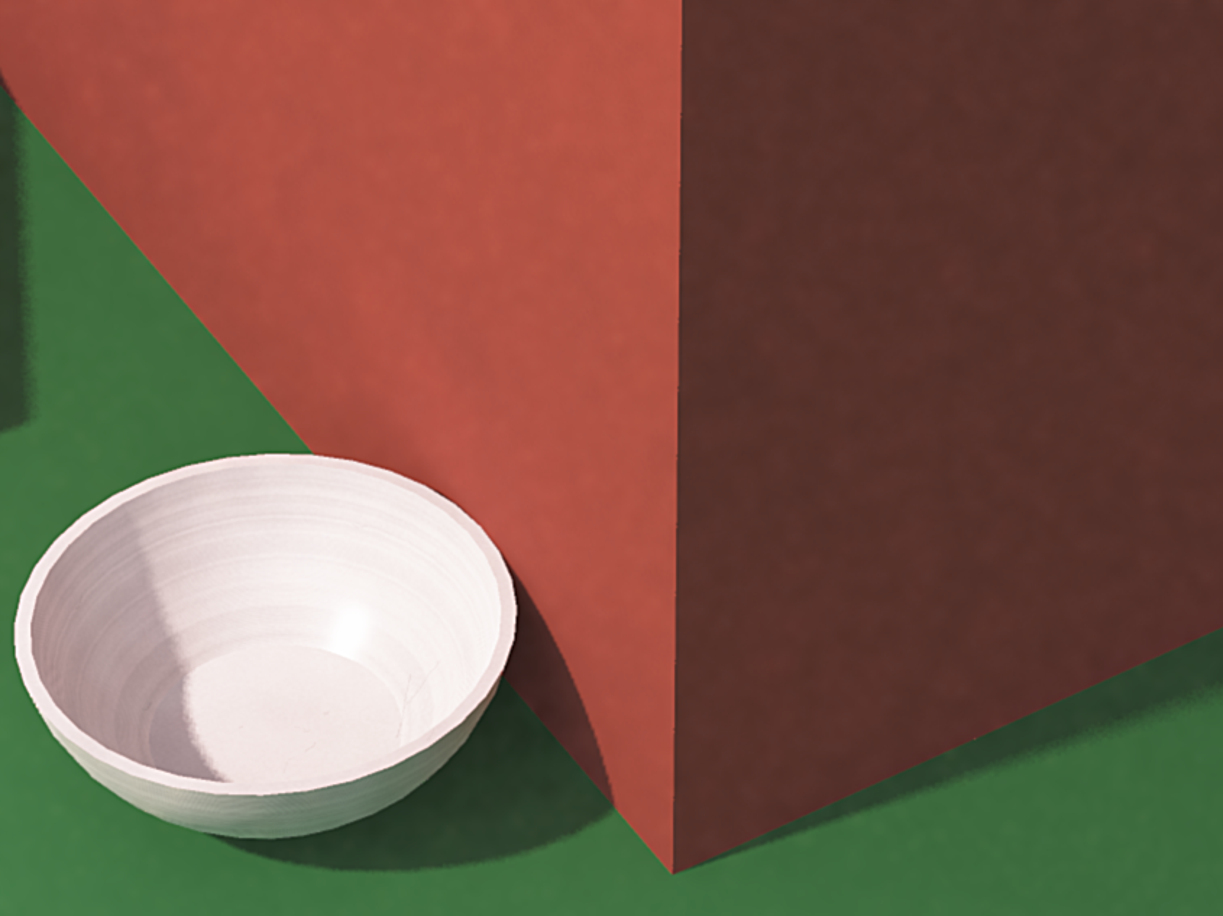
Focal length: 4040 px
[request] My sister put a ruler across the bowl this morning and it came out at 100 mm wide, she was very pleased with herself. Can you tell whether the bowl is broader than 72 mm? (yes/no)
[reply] Yes
